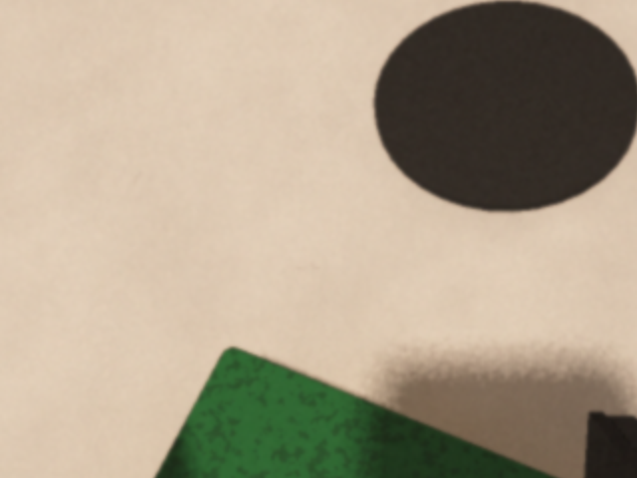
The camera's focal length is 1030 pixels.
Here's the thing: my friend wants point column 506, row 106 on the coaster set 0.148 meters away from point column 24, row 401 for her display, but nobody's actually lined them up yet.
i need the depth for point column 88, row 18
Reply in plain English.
The camera depth at point column 88, row 18 is 0.393 meters.
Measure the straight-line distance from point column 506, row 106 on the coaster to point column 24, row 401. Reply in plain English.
The 3D distance between point column 506, row 106 on the coaster and point column 24, row 401 comes to 0.178 meters.
